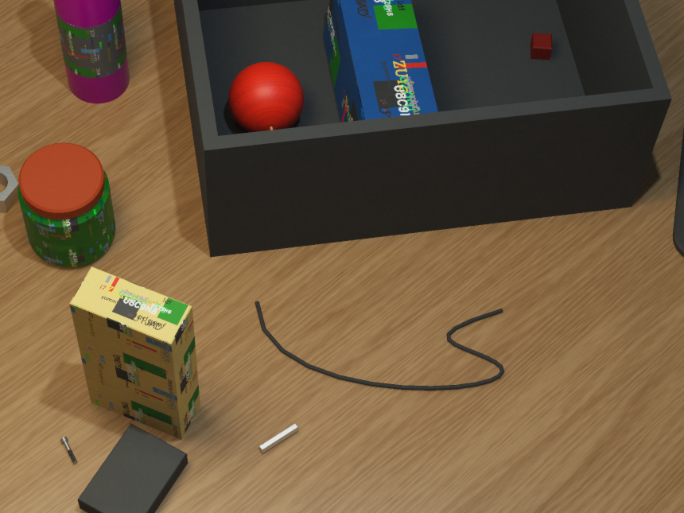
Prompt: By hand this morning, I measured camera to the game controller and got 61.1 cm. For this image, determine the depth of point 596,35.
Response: 146.9 cm

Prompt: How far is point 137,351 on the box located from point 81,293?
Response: 6.4 cm

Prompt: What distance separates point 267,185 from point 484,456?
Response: 29.8 cm

